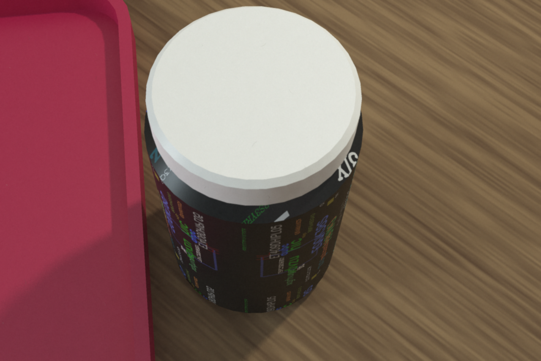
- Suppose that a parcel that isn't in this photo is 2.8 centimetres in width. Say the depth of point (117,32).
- 37.2 centimetres
